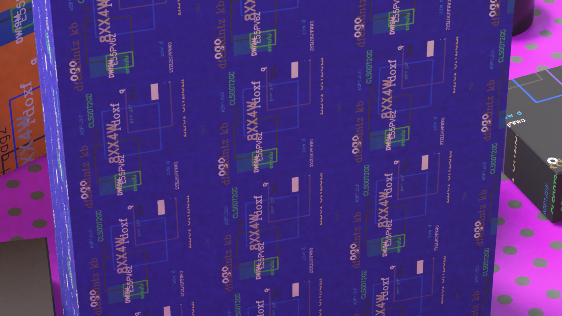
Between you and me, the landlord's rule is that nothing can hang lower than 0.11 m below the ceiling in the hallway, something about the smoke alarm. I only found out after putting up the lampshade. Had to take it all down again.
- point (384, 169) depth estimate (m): 0.701
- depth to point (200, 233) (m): 0.695
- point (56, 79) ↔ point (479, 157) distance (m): 0.171
